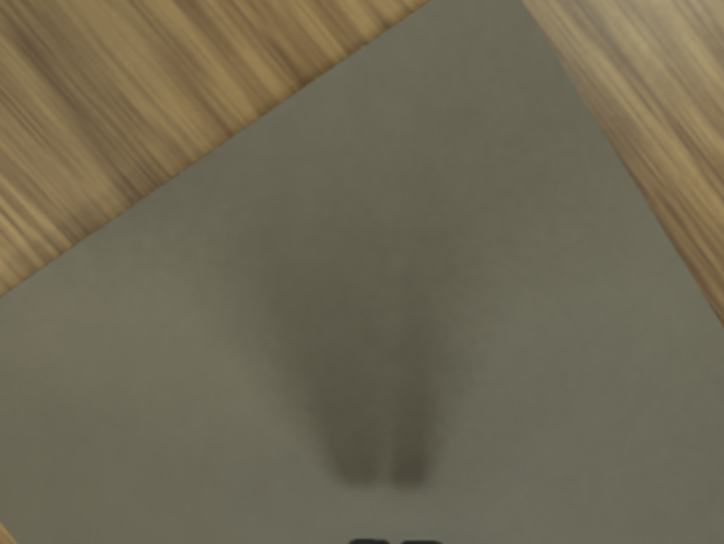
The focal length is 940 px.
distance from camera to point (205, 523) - 13.9 cm
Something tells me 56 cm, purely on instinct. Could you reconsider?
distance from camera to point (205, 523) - 13.9 cm
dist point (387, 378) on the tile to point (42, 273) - 5 cm
